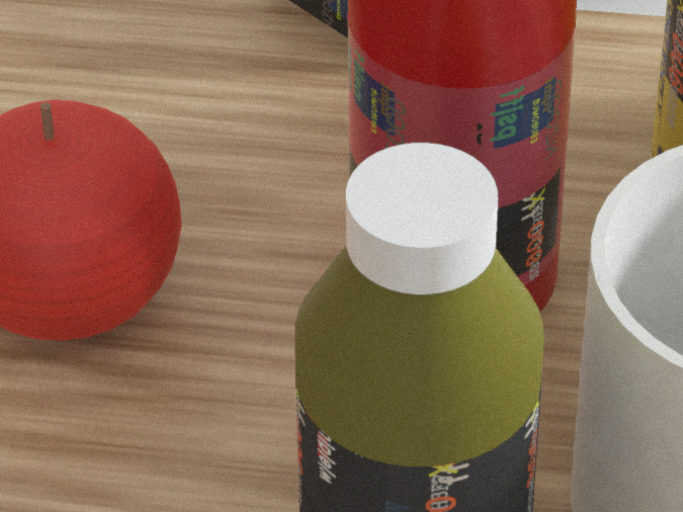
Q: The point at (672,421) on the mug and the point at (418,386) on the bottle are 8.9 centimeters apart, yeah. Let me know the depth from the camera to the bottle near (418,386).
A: 69.7 centimeters
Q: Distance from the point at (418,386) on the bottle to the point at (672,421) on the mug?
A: 8.9 centimeters
